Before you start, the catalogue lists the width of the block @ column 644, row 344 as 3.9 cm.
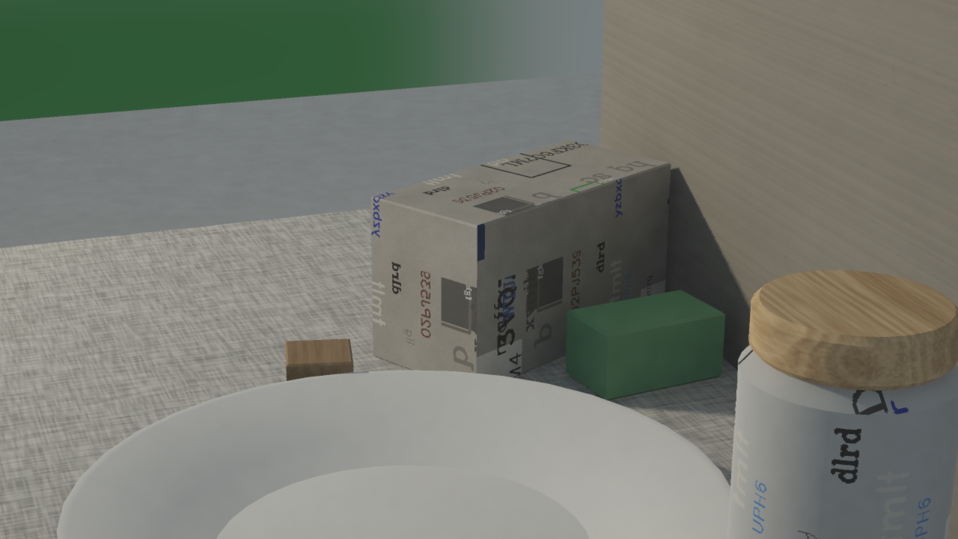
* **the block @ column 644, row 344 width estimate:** 3.9 cm
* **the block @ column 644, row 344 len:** 6.4 cm
